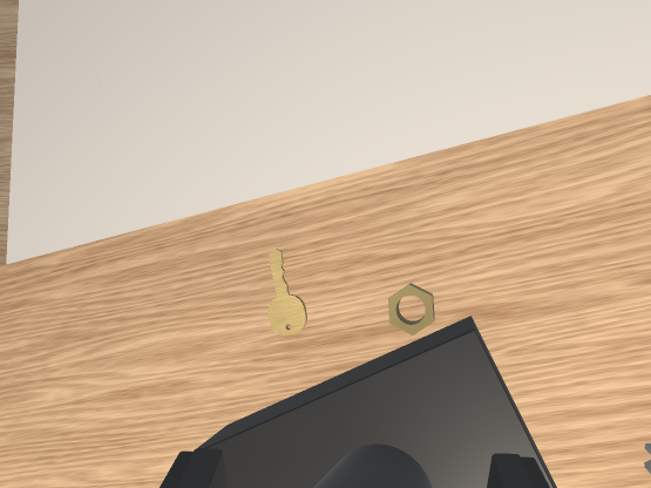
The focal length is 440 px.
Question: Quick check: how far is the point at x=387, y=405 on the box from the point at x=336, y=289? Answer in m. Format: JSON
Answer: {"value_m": 0.081}

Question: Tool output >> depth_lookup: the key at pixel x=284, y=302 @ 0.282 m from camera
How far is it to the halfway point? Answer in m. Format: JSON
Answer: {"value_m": 0.141}

